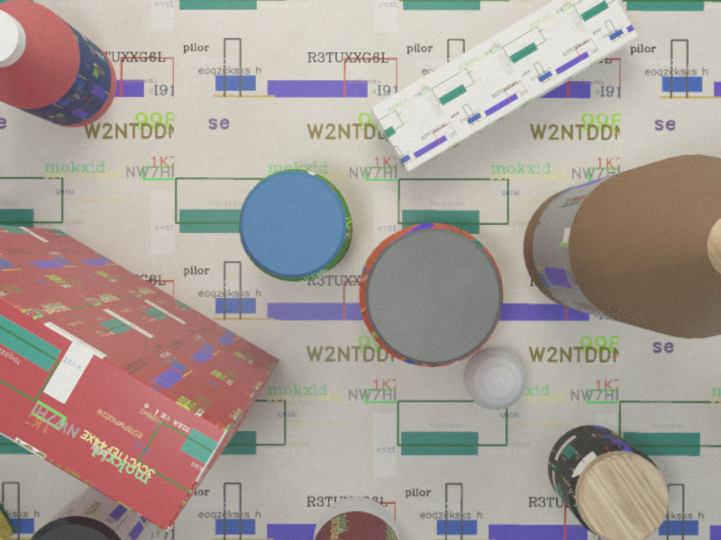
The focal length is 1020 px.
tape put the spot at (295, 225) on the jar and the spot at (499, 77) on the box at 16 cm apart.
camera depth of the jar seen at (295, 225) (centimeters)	48
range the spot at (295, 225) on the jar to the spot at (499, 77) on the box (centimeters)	16
